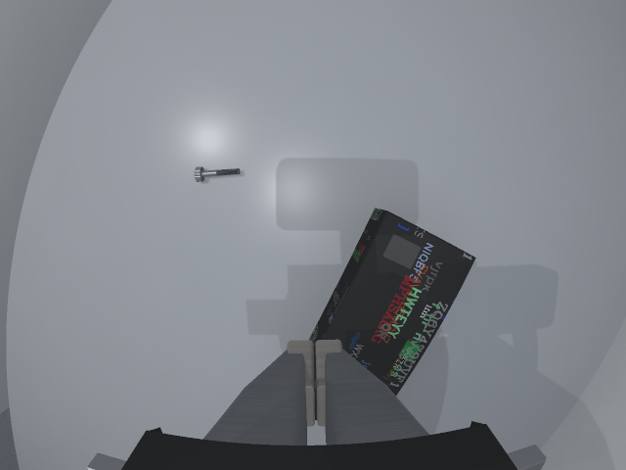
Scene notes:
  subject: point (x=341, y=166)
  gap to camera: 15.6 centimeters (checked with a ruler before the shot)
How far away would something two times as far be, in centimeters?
31.2
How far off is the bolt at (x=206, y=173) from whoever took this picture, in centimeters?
15.1
